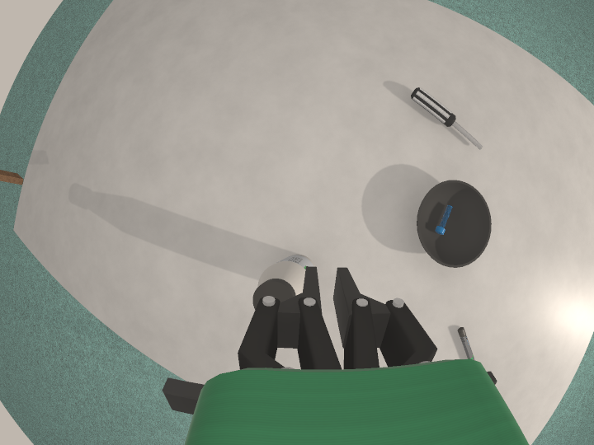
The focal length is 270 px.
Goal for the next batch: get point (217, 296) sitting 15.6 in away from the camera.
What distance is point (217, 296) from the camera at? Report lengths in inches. 13.7 in
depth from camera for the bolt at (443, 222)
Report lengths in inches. 12 in
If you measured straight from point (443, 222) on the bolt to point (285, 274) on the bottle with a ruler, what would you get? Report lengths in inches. 8.6 in
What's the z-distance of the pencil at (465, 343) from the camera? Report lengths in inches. 11.6 in
